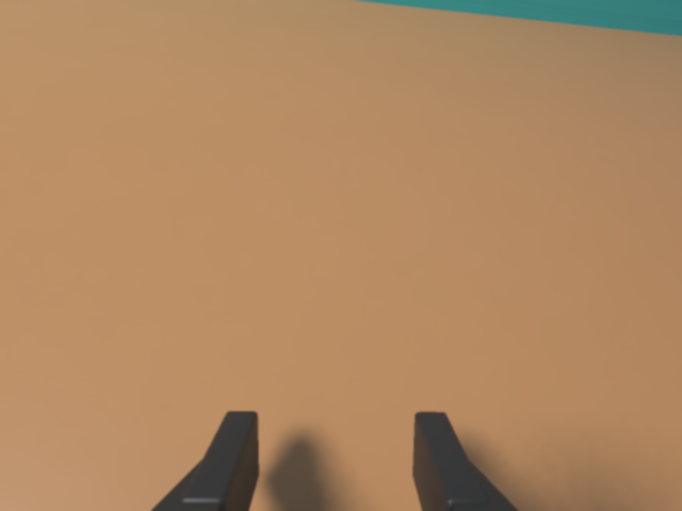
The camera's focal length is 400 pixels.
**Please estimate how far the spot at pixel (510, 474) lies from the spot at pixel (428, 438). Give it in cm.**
I'd say 5.6 cm.

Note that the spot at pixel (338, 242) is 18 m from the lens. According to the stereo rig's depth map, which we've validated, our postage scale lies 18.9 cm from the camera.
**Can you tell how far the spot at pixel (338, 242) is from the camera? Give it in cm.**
18 m can't be right. It looks like about 17.8 cm.

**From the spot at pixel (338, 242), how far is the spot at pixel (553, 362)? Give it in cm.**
That's roughly 9.8 cm.

